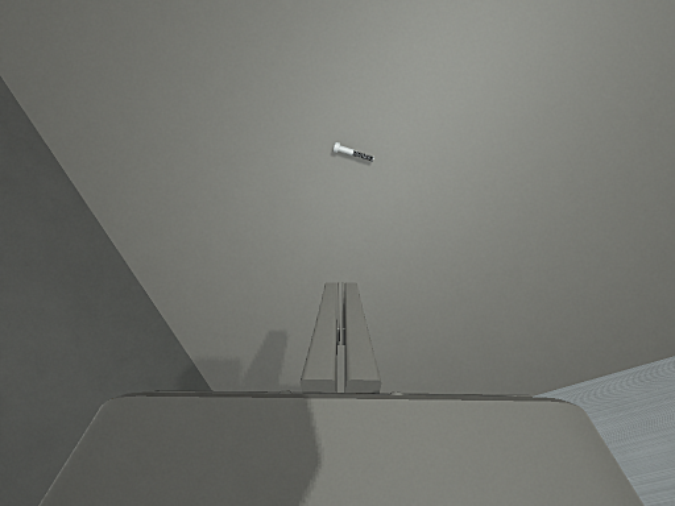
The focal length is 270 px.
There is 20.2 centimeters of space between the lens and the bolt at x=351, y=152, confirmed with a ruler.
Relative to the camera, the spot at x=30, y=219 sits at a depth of 34.4 centimeters.
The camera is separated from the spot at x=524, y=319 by 23.5 centimeters.
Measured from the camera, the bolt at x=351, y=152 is 20.2 centimeters away.
